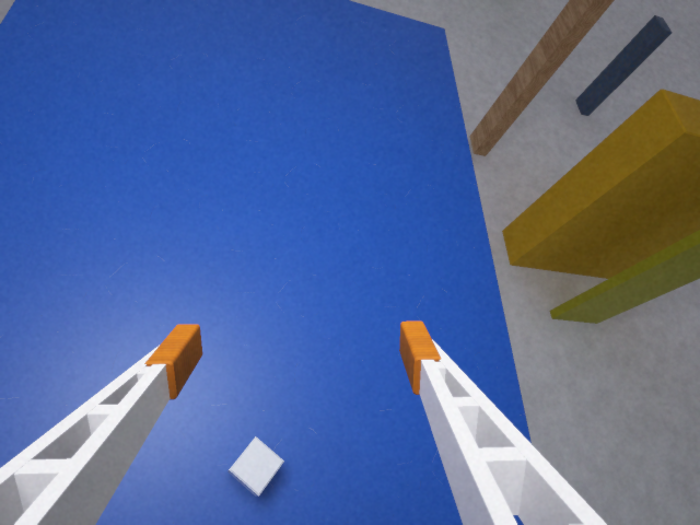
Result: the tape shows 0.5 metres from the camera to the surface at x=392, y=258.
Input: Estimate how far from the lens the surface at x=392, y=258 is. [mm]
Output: 500 millimeters.
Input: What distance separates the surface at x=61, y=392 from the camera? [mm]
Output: Roughly 342 millimeters.
